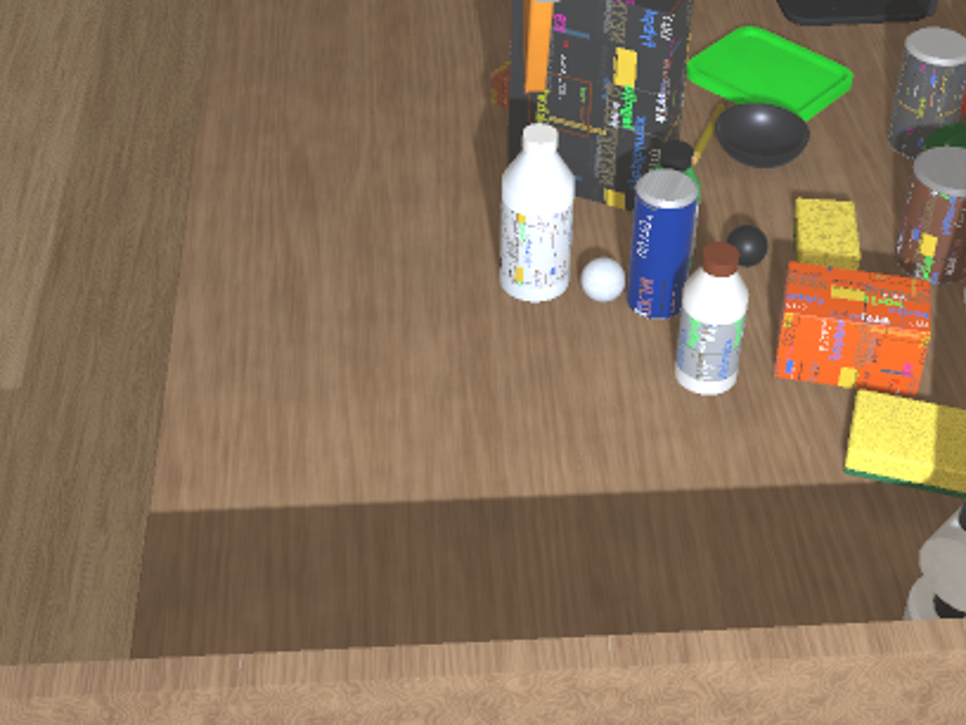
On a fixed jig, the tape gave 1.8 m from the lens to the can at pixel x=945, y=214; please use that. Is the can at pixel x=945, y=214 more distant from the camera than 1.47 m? Yes.
